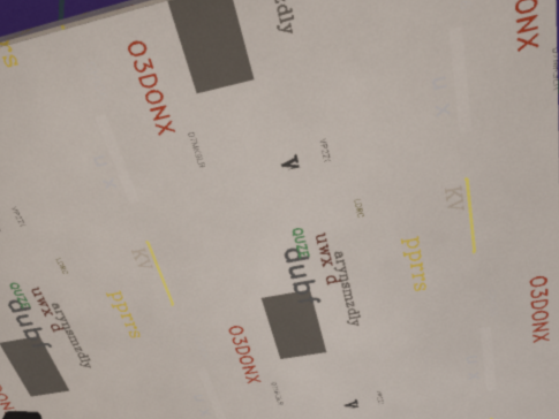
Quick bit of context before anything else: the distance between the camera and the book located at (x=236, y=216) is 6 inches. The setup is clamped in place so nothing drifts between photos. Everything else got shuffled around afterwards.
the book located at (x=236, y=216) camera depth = 6 inches
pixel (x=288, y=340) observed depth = 7 inches
